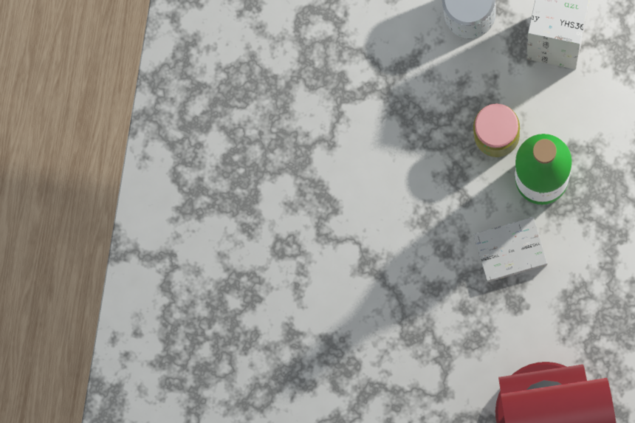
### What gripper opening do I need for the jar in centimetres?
6 centimeters, roughly.

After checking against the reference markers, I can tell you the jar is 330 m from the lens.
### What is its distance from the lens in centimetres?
I think there's been a mix-up: it looks like 330 centimeters, not 330 m.

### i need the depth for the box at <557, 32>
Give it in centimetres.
Around 320 centimeters.

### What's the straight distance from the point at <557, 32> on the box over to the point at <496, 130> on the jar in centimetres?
My estimate is 18 centimeters.

